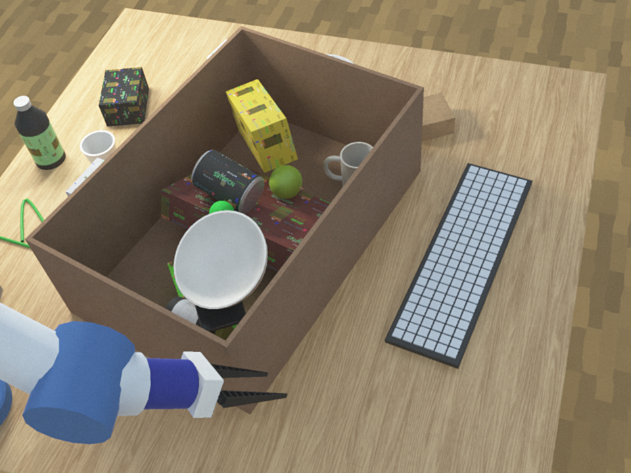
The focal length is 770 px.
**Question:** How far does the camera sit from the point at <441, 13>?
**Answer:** 2.96 m.

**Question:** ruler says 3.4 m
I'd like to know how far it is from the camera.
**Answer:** 3.4 m.

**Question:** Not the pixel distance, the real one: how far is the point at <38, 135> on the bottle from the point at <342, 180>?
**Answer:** 0.71 m.

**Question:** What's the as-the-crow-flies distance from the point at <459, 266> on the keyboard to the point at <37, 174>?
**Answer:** 1.03 m.

